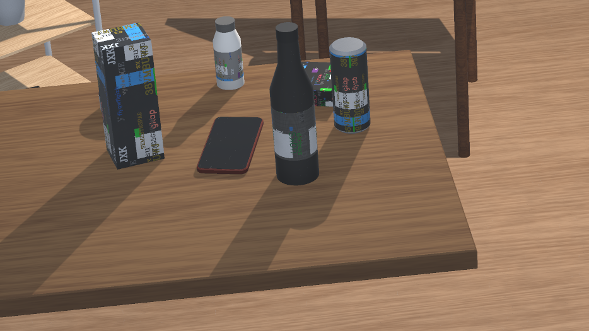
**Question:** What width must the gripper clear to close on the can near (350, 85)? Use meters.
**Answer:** 0.05 m.

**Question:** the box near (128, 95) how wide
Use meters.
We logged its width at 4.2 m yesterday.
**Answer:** That 4.2 m doesn't fit this picture. I'd estimate 0.08 m.

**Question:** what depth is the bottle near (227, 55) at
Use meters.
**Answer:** 2.79 m.

